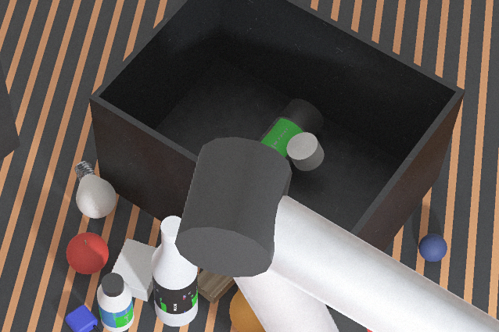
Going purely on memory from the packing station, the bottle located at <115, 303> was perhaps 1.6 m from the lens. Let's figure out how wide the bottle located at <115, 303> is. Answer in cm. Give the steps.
Distance ~ 164.5 cm
Endpoints: (99, 305), (131, 299)
Size in pixels = sqrt((131 - 99)**2 + (305 - 299)**2) = 33 px
Focal length ~ 1230 px
Real size = distance * size in pixels / focal length = 164.5 * 33 / 1230 = 4.4 cm
